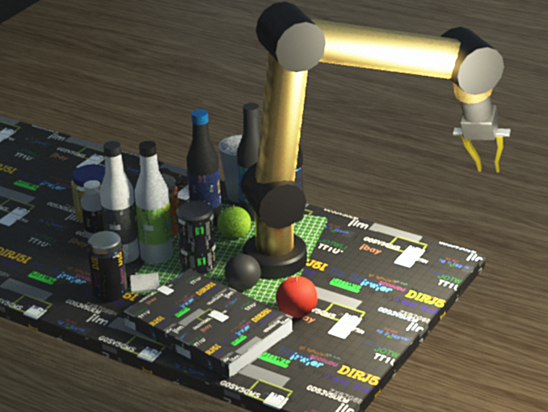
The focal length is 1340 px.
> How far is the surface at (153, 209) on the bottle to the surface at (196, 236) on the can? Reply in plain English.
It comes to 0.1 m.
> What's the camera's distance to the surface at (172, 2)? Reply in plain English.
Close to 5.63 m.
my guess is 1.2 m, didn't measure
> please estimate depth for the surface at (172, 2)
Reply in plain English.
That's 5.63 m.
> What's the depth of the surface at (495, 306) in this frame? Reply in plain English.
Looks like 3.7 m.
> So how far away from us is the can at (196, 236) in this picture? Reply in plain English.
Its depth is about 2.37 m.
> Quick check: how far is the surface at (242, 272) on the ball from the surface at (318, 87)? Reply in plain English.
Around 2.63 m.
